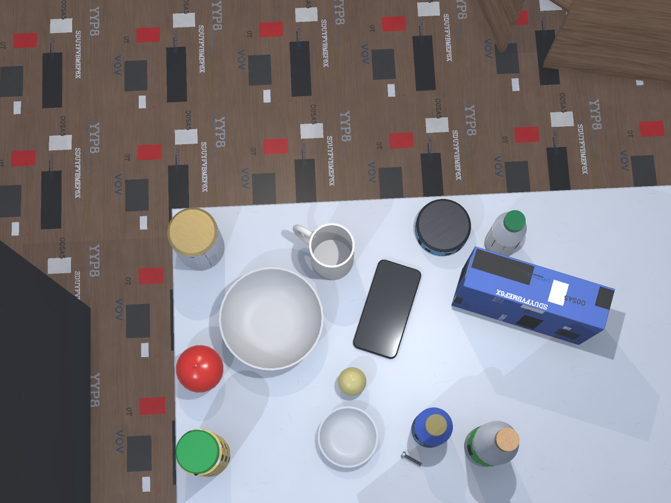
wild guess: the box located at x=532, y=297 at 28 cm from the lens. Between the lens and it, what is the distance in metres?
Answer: Close to 1.5 m.
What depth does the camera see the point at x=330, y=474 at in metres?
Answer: Around 1.61 m.
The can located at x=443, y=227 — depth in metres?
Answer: I'd estimate 1.65 m.
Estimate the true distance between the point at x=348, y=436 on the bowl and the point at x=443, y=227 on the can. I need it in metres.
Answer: About 0.35 m apart.
